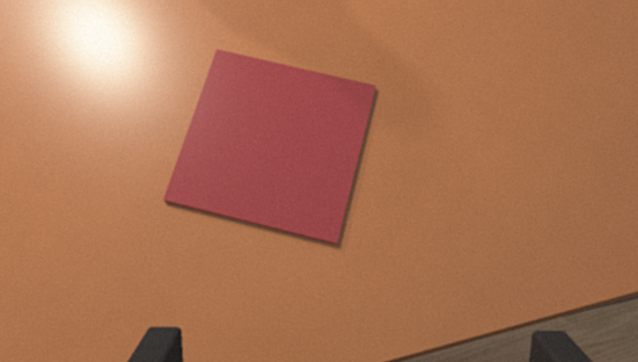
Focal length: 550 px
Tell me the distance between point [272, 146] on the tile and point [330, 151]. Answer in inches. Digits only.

1

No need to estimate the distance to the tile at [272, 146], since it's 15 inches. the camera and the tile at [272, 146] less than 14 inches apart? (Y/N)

N

